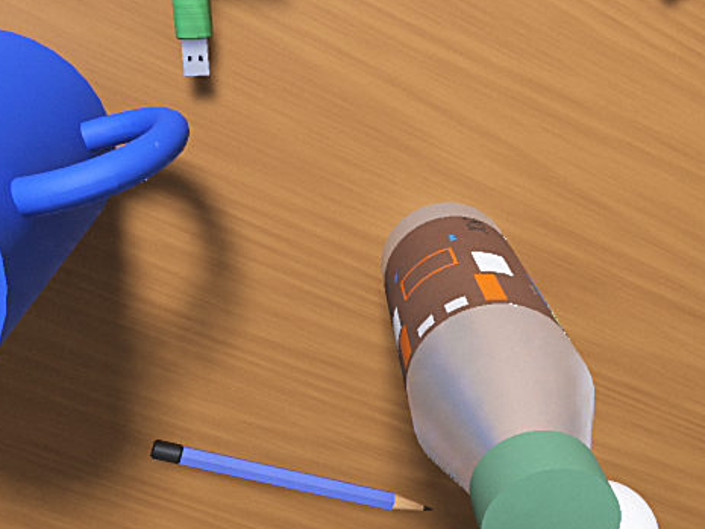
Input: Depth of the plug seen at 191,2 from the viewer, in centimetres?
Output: ~23.5 centimetres
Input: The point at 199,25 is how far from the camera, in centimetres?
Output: ~23.8 centimetres
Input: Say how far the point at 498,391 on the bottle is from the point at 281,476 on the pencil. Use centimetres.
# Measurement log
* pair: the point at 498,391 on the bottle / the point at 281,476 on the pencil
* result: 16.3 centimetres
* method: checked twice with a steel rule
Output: 16.3 centimetres
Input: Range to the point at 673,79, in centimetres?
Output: ~26.6 centimetres
